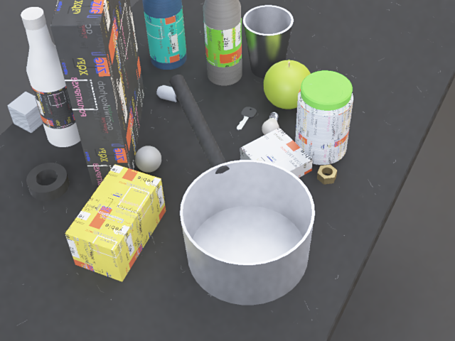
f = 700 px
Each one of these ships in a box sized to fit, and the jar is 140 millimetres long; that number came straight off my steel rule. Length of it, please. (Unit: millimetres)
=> 140 millimetres
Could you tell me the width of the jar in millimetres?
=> 76 millimetres
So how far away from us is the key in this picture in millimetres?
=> 1136 millimetres
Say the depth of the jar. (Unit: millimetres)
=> 981 millimetres
